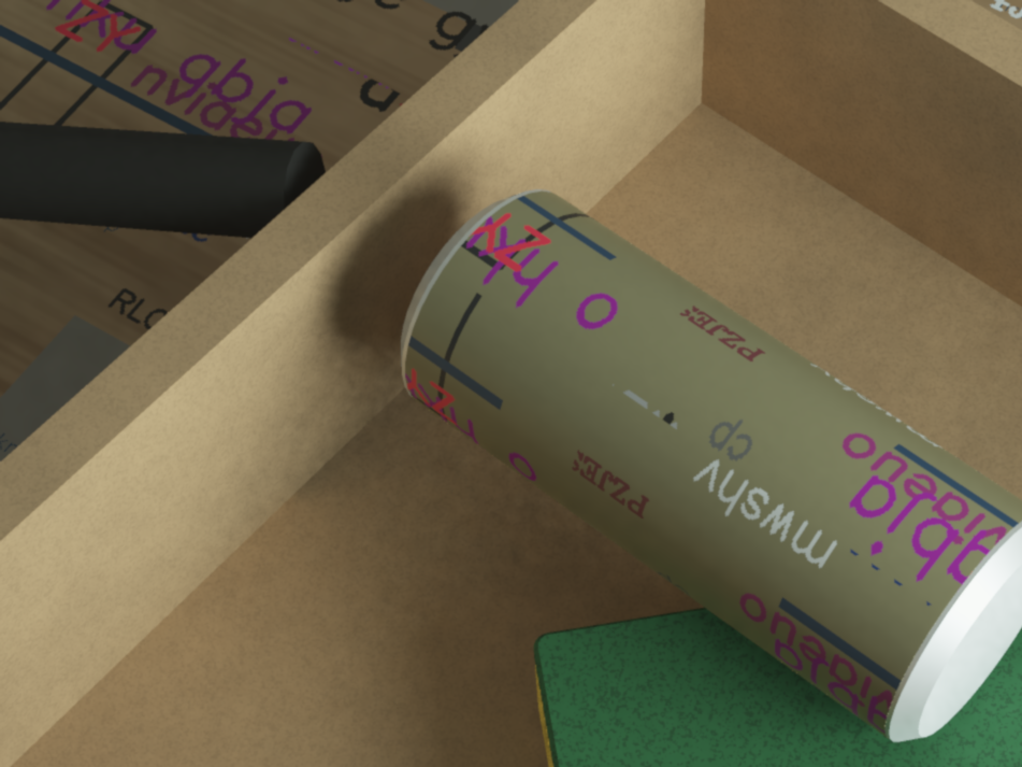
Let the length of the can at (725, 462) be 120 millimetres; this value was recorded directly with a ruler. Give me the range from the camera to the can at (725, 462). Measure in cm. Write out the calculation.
Physical size = 12.0 cm (from the question)
Edge pixels: (429, 268), (1004, 652)
Size in pixels = sqrt((1004 - 429)**2 + (652 - 268)**2) = 691 px
Focal length ~ 2320 px
Distance = focal length * physical size / size in pixels = 2320 * 12.0 / 691 = 40.3 cm
